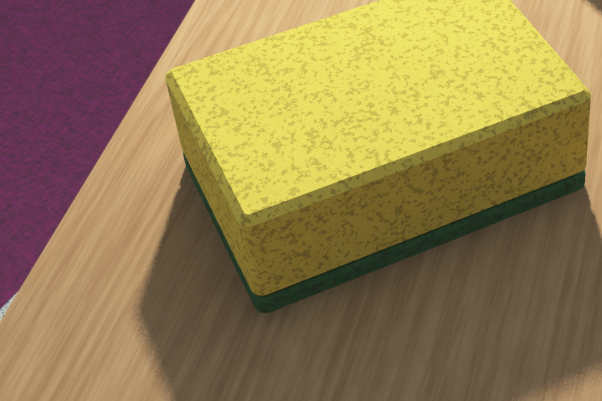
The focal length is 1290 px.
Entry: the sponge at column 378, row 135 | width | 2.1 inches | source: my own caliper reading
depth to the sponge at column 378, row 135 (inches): 9.7
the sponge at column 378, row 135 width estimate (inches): 2.1
